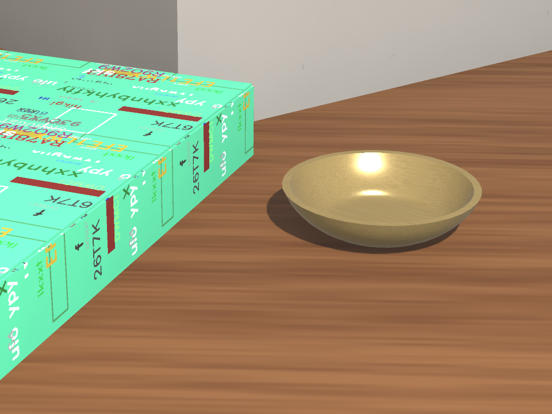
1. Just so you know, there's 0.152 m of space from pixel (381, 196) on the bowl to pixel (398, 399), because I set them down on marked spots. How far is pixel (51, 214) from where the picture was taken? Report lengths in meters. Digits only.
0.474
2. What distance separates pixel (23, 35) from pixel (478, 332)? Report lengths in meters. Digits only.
0.364
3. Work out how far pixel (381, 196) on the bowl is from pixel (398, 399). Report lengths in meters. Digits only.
0.152
